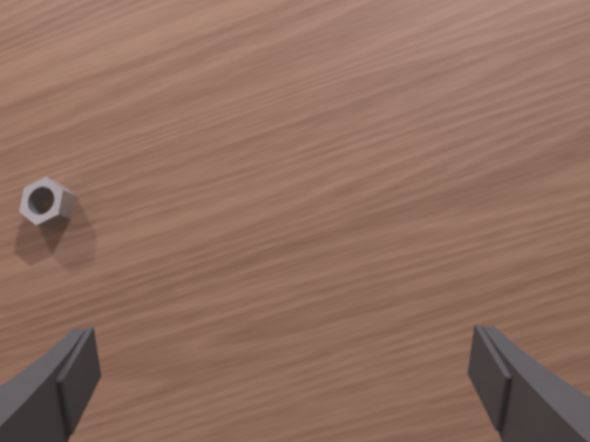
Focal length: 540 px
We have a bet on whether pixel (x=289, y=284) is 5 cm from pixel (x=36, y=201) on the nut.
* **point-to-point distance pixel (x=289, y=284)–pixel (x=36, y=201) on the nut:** 10.2 cm
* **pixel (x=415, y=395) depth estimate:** 17.2 cm
